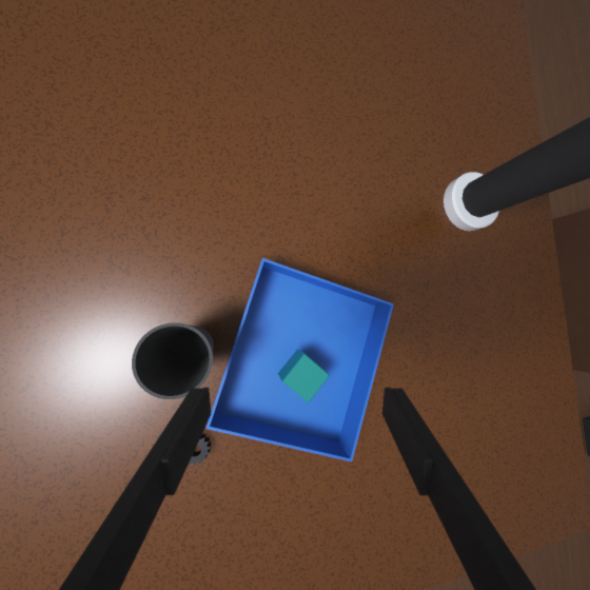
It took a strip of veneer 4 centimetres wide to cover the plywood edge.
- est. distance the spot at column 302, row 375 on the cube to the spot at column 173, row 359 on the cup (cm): 15.4
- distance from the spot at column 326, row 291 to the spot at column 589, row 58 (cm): 245.5
